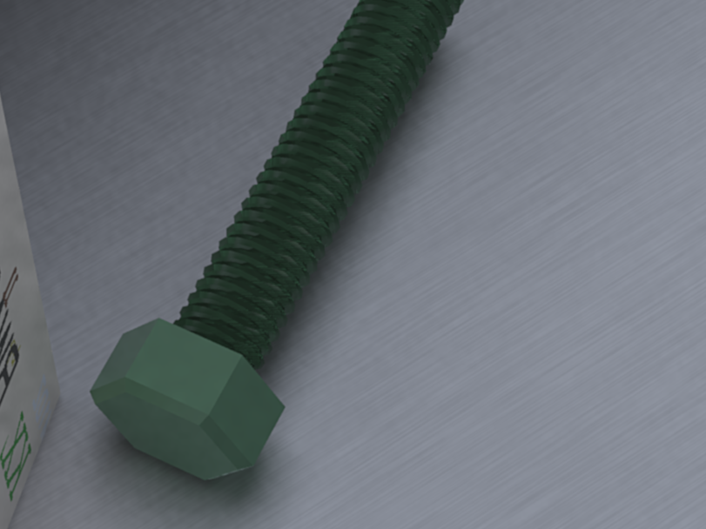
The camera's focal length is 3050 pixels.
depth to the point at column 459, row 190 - 0.636 m
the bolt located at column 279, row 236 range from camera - 0.605 m
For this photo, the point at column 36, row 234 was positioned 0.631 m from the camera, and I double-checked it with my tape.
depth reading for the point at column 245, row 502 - 0.604 m
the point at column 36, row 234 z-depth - 0.631 m
